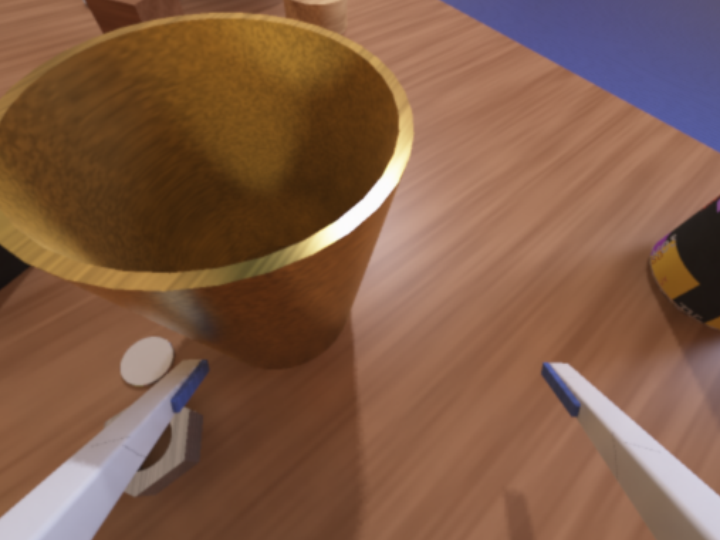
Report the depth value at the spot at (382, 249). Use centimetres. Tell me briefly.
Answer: 17cm from the camera.
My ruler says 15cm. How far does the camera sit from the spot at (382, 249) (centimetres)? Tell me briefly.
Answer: No need to estimate: it's 15cm.
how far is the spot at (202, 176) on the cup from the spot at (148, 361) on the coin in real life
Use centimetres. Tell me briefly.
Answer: It comes to 7cm.
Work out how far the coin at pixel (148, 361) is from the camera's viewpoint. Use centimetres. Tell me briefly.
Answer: Depth: 12cm.
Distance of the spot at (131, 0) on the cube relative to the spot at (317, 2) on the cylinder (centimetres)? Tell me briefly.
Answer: It comes to 10cm.
